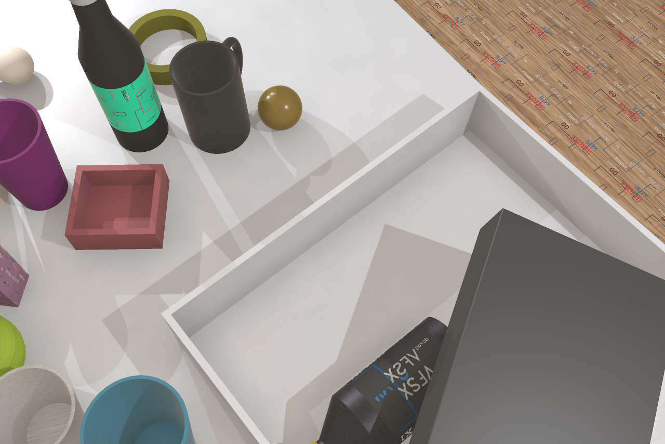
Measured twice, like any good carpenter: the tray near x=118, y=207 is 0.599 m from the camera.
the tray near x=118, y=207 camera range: 0.599 m
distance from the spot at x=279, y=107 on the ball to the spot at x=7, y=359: 0.274 m
